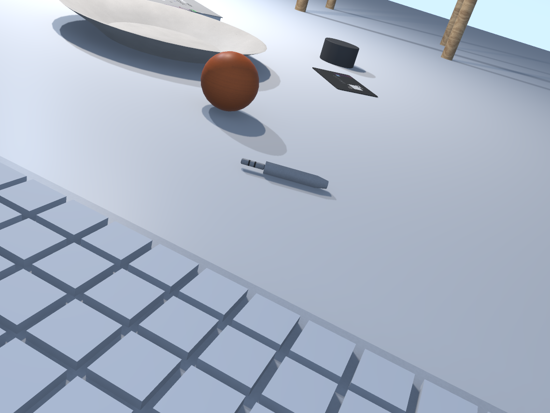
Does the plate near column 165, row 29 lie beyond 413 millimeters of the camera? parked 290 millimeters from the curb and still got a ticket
yes

